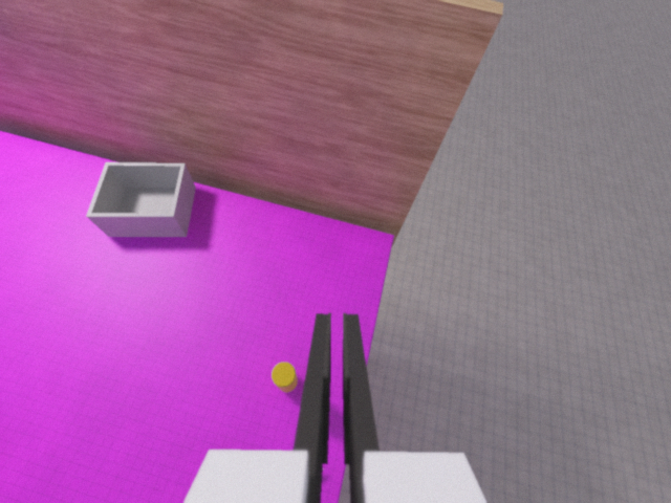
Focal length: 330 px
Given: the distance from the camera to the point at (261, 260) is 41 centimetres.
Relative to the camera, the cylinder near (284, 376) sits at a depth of 30 centimetres.
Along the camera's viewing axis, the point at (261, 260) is 41 centimetres out.
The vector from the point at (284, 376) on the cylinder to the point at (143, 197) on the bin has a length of 32 centimetres.
